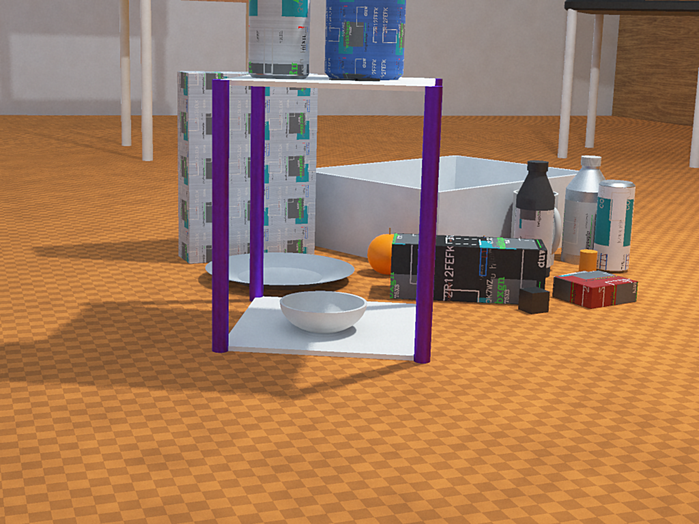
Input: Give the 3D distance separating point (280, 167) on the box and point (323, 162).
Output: Straight line: 49.8 inches.
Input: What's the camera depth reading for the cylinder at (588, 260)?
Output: About 59.6 inches from the camera.
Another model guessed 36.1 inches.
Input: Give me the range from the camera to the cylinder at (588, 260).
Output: Estimated at 59.6 inches.
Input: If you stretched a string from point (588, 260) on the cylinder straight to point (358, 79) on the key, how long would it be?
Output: Close to 22.4 inches.
